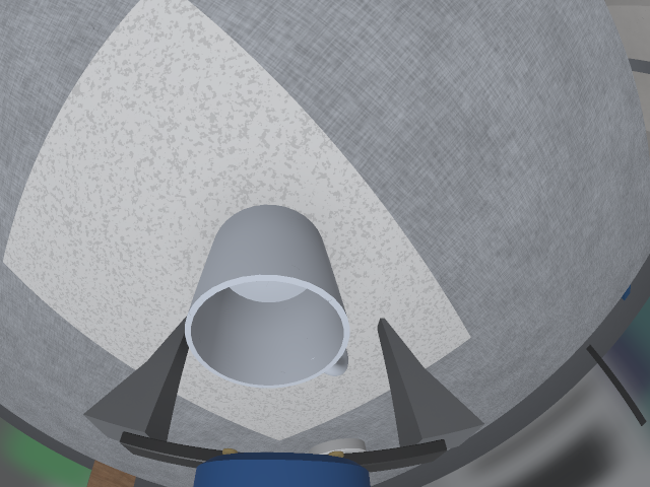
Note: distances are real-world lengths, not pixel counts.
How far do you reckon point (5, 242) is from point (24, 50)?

Approx. 174mm

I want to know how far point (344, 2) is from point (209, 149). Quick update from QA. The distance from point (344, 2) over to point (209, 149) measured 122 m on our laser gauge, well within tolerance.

Roughly 122mm. The 122 m figure must have the wrong number or unit.

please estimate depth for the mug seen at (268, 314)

Approx. 201mm

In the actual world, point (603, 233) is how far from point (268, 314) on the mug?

Approx. 423mm

